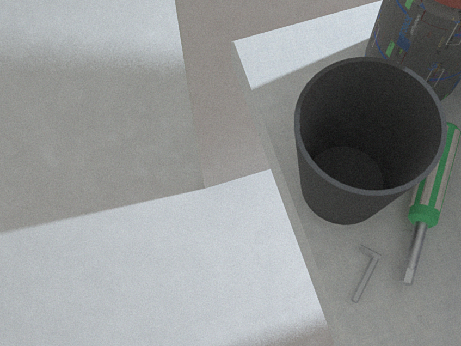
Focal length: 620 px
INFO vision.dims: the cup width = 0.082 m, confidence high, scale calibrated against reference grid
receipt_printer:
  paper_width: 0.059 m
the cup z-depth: 0.382 m
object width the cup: 0.082 m
